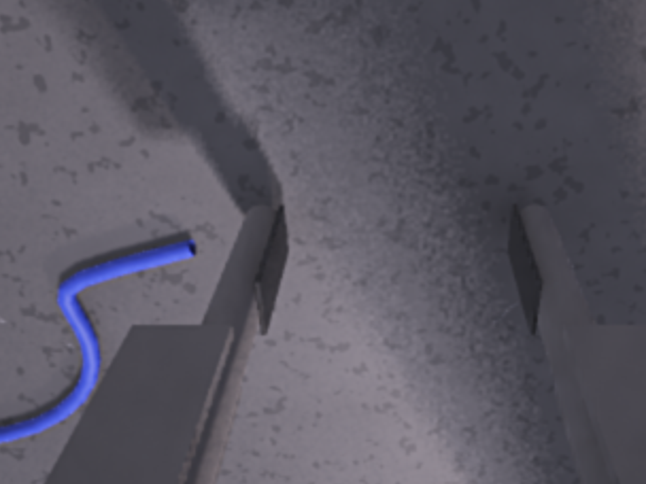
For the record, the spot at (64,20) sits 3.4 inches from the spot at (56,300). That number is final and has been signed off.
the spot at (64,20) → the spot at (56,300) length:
3.4 inches
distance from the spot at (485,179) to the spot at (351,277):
1.9 inches
